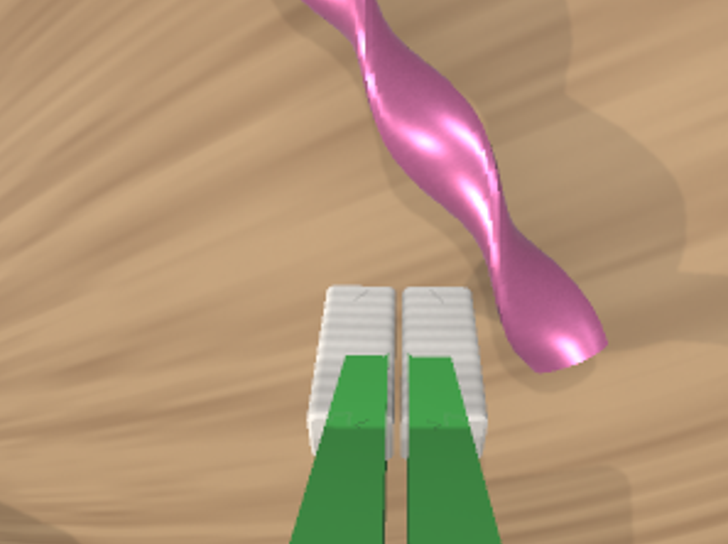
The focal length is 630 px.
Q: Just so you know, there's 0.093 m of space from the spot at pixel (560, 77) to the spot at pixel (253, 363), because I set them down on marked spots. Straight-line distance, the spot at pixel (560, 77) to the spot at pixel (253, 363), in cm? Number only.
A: 9.3
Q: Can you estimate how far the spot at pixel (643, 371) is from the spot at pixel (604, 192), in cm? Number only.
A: 3.7
